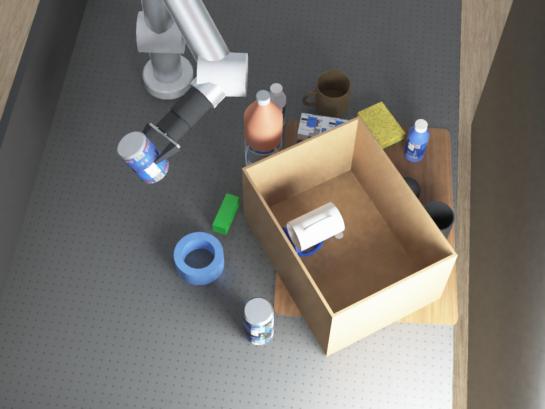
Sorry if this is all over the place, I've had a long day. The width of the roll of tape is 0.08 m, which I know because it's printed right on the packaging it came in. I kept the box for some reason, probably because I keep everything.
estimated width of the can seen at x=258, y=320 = 0.05 m
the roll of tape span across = 0.08 m
